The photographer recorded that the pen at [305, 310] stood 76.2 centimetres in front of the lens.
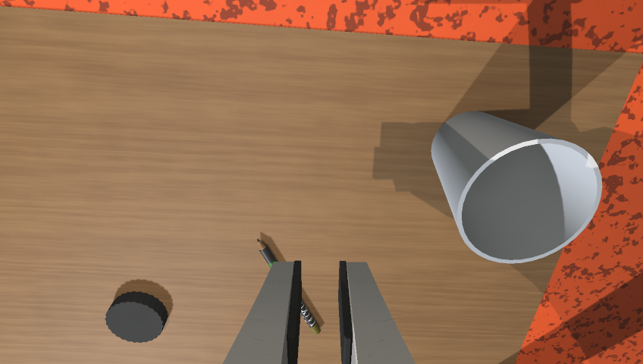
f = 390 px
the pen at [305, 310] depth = 76.2 centimetres
